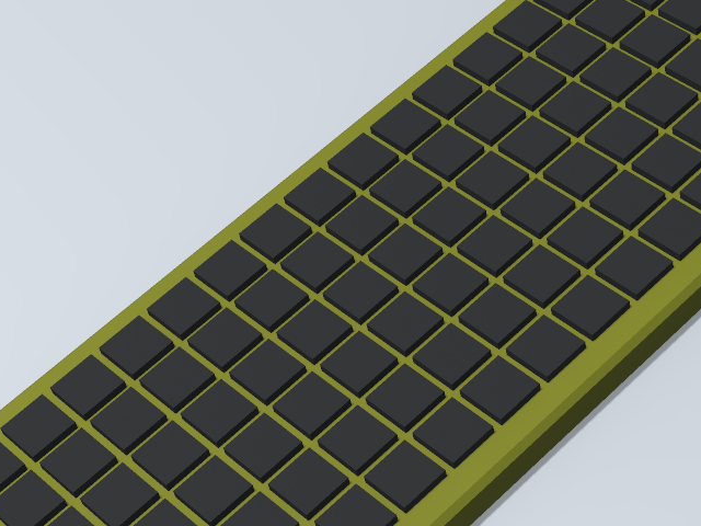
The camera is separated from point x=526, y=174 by 0.618 m.
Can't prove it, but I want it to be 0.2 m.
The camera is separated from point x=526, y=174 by 0.618 m.
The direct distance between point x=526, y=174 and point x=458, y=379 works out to 0.079 m.
